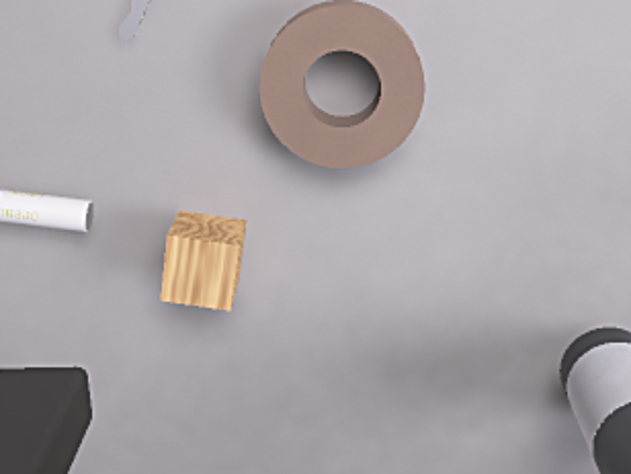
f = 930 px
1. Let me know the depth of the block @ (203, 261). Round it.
Looks like 15in.
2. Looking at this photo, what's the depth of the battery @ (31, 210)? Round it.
The battery @ (31, 210) sits about 16in away.
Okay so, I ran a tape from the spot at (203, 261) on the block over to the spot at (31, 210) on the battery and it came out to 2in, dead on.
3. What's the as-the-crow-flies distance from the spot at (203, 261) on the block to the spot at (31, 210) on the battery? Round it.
The answer is 2in.
